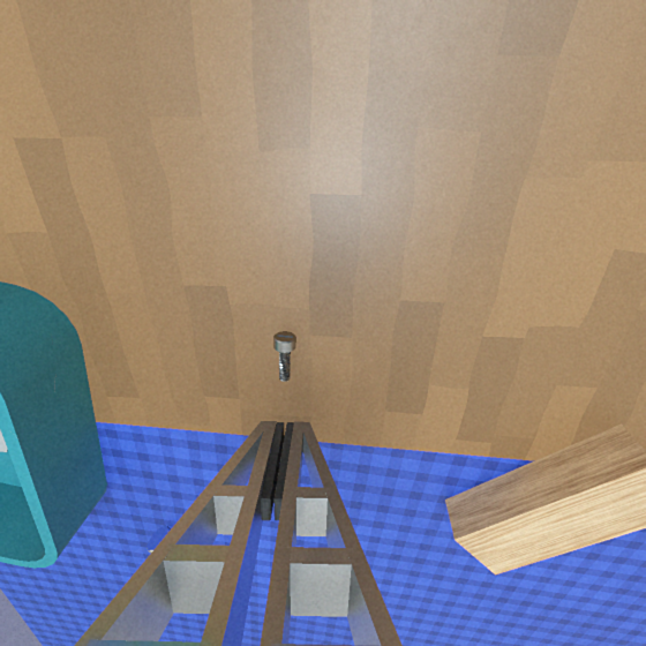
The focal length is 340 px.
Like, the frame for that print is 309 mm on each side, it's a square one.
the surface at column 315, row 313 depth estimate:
168 mm
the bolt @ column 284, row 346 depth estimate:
165 mm
